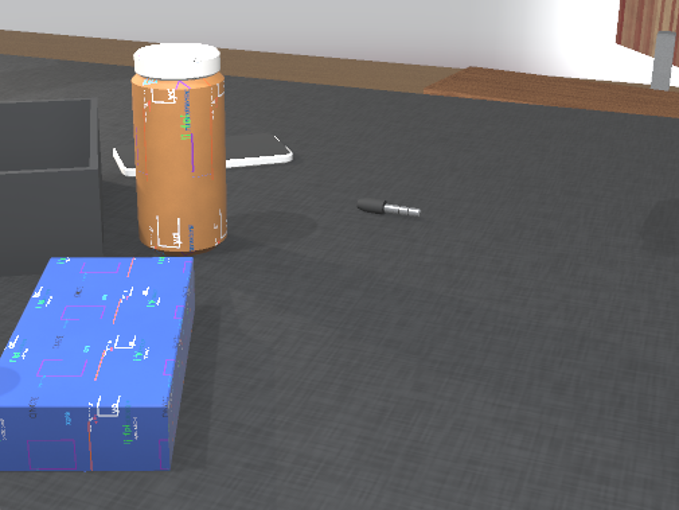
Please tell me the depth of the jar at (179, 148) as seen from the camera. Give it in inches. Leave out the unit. 28.3
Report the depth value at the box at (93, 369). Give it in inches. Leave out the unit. 20.7
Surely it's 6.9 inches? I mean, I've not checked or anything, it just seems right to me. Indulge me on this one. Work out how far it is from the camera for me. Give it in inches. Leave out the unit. 20.7
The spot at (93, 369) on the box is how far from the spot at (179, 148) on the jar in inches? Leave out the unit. 9.2
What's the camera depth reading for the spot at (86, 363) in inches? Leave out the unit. 20.8
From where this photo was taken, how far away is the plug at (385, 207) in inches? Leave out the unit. 33
